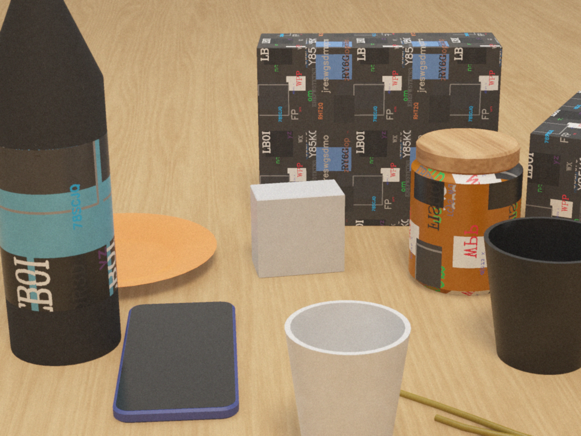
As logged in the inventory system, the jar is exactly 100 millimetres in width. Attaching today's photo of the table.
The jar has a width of 100 millimetres.
